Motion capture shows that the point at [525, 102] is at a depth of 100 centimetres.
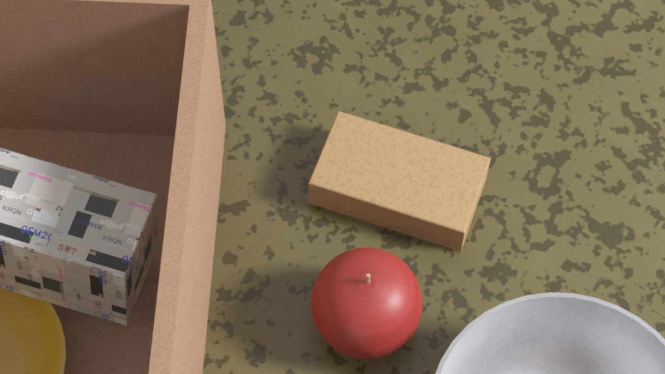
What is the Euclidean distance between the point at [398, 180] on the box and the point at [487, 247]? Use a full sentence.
The 3D distance between the point at [398, 180] on the box and the point at [487, 247] comes to 7.2 centimetres.
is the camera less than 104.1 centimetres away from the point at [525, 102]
yes
